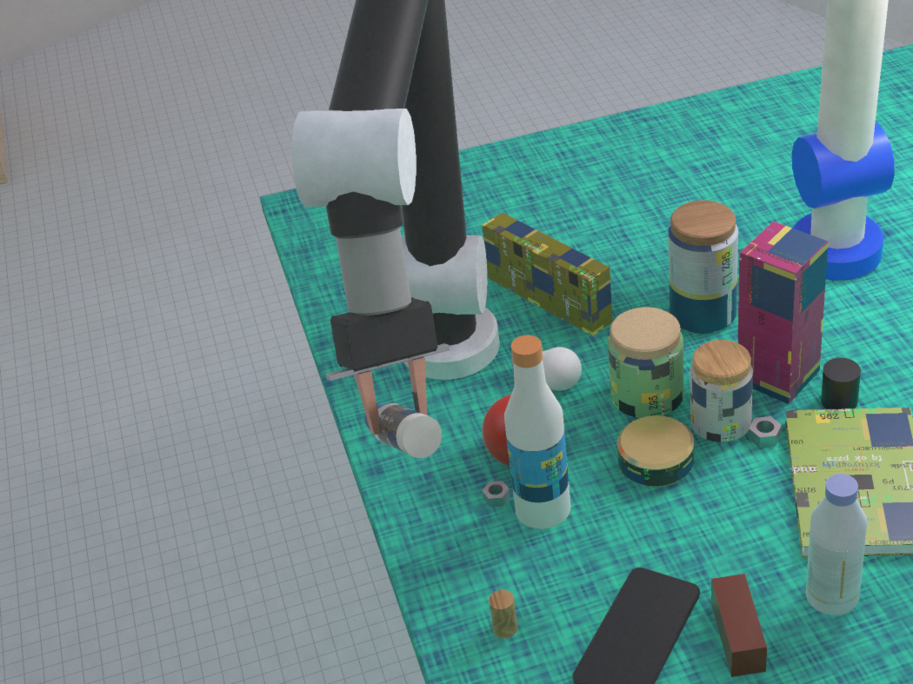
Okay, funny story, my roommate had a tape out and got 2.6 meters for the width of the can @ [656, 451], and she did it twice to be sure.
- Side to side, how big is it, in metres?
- It looks closer to 0.08 meters, so I'd double-check that 2.6 meters.
